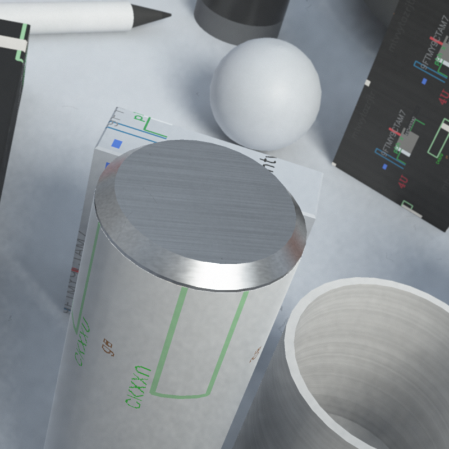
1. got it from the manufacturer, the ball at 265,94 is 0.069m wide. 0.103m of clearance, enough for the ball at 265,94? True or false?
True
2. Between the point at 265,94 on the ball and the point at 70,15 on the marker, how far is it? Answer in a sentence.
It comes to 0.168m.
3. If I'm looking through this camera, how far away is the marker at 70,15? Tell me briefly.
0.62m from the camera.
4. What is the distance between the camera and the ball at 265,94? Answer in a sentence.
The depth is 0.541m.
